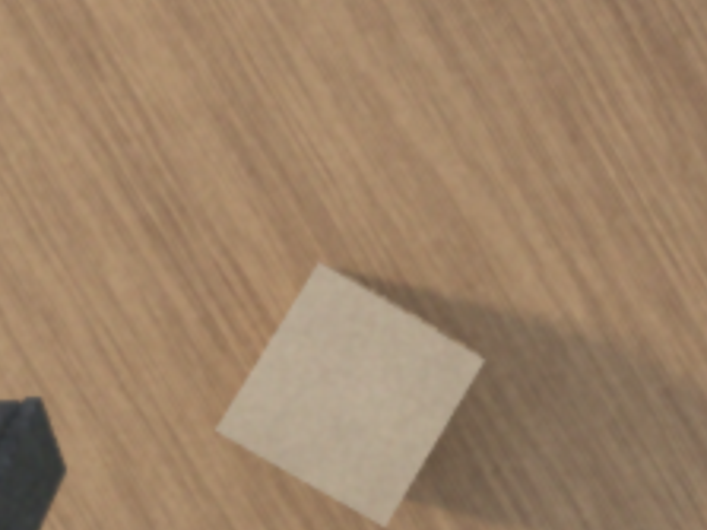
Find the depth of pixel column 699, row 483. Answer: 232 mm
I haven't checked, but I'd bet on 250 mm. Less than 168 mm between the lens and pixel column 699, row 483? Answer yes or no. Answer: no
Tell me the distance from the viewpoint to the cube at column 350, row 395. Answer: 205 mm
